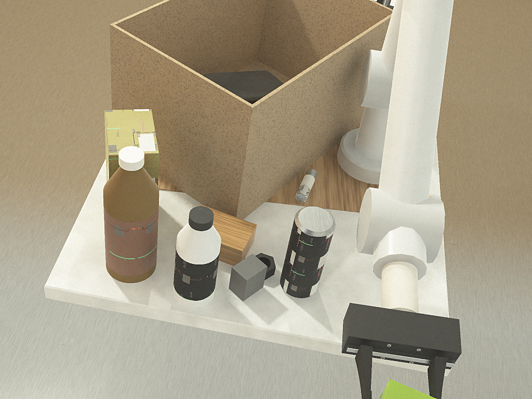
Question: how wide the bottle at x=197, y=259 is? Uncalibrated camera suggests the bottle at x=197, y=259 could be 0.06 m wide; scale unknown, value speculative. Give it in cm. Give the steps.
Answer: Depth ≈ 87.1 cm
Endpoints: (175, 254), (218, 259)
Apparent span = sqrt((218 - 175)^2 + (259 - 254)^2) = 43 px
Focal length ≈ 690 px
True span = depth * apparent span / focal length = 87.1 * 43 / 690 = 5.4 cm
